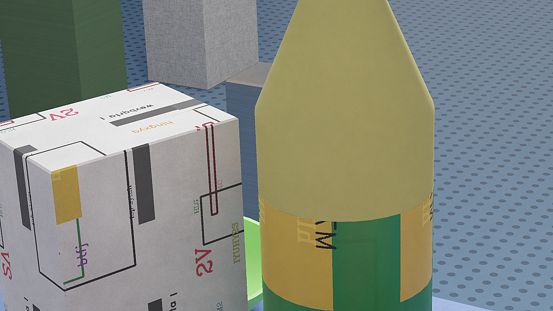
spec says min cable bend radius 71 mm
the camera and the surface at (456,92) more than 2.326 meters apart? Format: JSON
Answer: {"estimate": true}
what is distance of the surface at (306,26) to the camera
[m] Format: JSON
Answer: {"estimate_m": 0.495}
